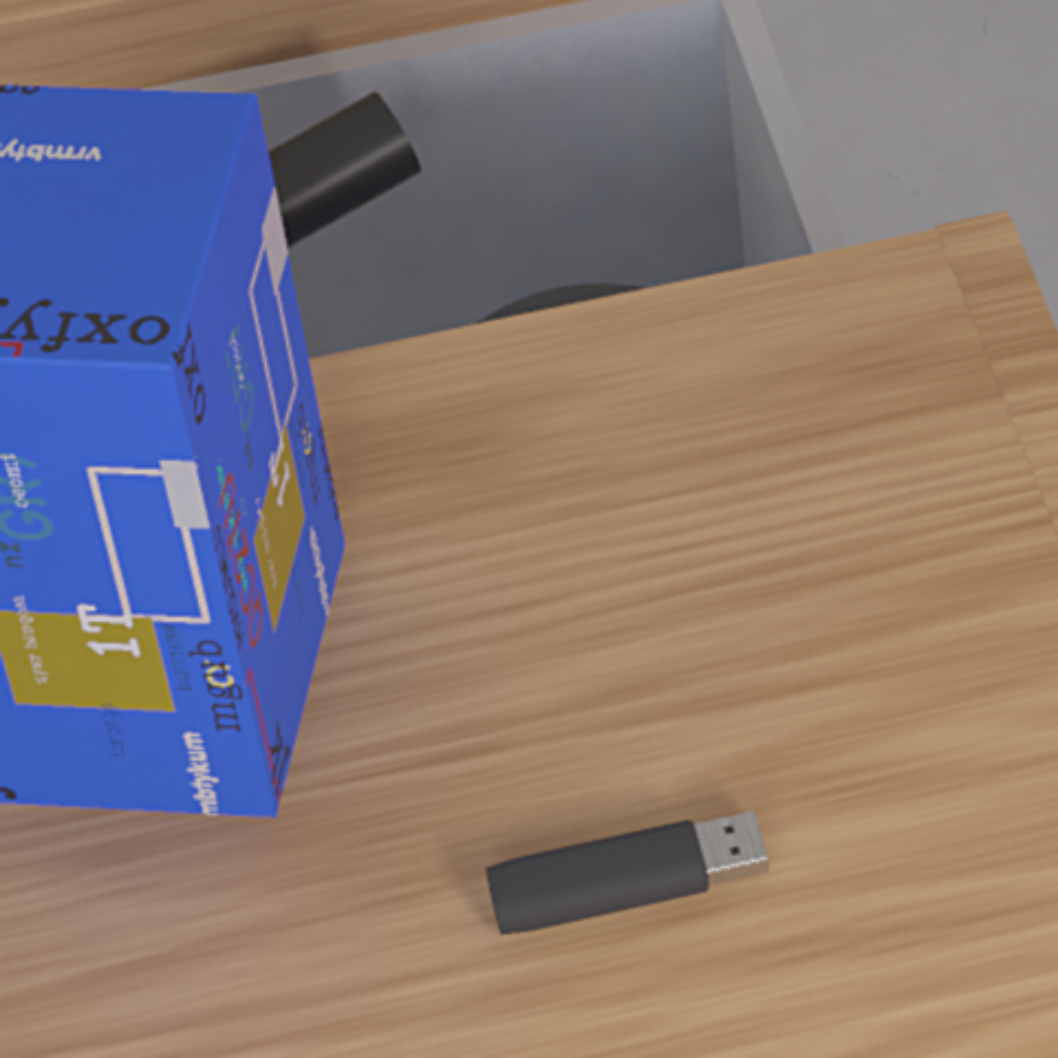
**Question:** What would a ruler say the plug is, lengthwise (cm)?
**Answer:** 5.2 cm

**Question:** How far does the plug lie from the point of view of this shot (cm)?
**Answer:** 82 cm

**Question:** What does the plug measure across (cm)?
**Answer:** 1.4 cm

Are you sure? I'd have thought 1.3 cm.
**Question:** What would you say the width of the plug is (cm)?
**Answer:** 1.4 cm

